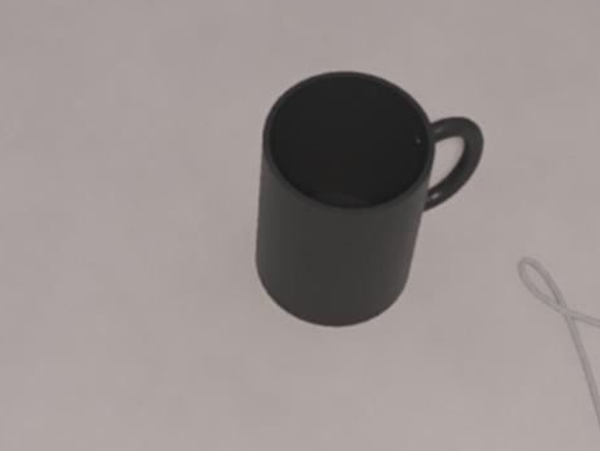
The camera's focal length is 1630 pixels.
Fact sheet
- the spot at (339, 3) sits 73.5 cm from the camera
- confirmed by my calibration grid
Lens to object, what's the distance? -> Depth: 73.5 cm.
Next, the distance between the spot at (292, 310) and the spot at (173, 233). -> Straight line: 6.1 cm.
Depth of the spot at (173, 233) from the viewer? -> 66.7 cm.
